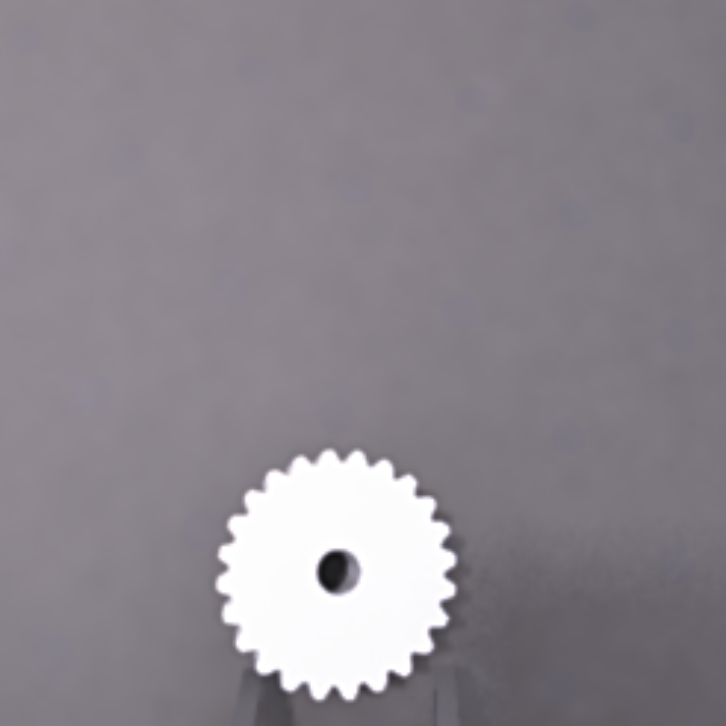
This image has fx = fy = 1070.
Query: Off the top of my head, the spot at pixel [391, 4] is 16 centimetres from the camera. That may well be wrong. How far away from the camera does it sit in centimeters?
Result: Around 20 centimetres.
